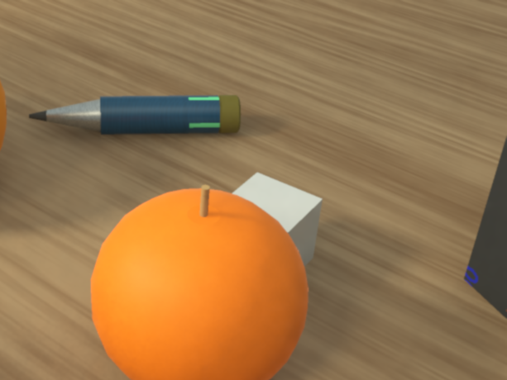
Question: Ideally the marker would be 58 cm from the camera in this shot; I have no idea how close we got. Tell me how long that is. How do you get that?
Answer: Distance ≈ 41.2 cm
Endpoints: (29, 116), (240, 114)
Span in pixels = √((240 - 29)² + (116 - 114)²) = 211 px
Focal length ≈ 870 px
Real span = distance · span in pixels / focal length = 41.2 · 211 / 870 = 10.0 cm
